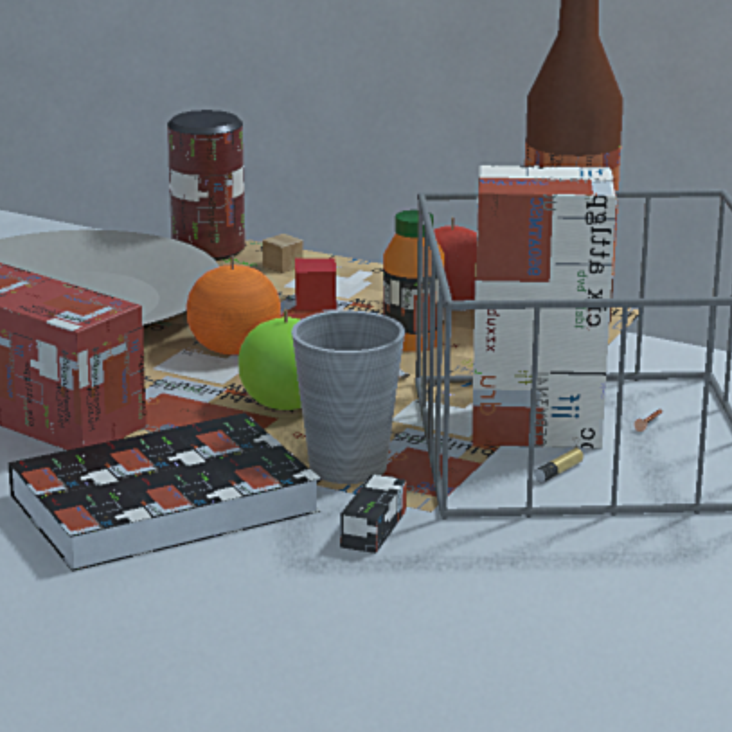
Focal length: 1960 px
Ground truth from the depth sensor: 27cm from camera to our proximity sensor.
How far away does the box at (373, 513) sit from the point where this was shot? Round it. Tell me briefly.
The distance between the lens and the box at (373, 513) is 124cm.

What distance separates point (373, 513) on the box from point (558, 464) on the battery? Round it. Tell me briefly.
The Euclidean distance from point (373, 513) on the box to point (558, 464) on the battery measures 16cm.

